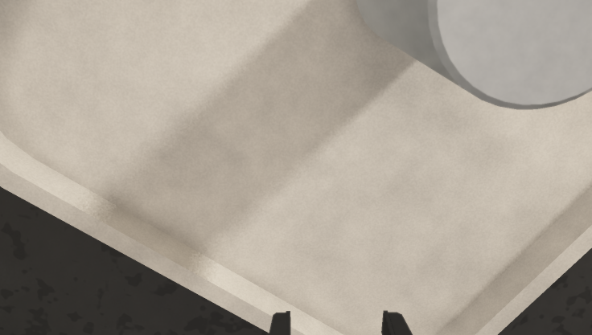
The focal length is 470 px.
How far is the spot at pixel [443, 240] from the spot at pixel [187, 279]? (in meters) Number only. 0.1
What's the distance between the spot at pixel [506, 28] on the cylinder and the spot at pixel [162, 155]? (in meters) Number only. 0.126
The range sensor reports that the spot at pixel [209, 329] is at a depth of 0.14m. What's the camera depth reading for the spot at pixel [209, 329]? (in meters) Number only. 0.14
